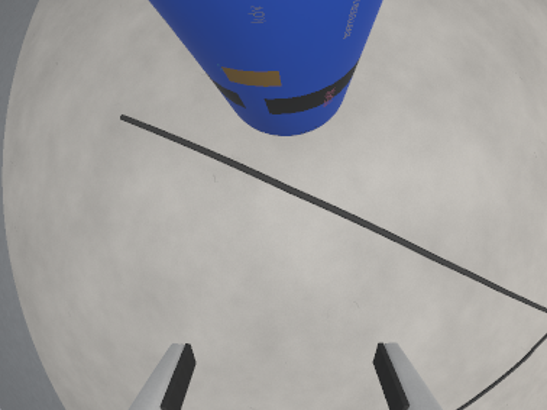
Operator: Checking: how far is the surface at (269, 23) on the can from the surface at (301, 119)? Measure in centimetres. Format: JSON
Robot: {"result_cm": 6.7}
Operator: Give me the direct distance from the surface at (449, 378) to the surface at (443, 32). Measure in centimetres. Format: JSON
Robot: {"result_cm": 24.9}
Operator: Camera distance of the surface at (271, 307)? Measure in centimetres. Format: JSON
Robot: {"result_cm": 14.1}
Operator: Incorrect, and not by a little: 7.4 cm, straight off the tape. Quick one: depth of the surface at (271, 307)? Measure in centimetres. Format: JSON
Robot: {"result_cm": 7.4}
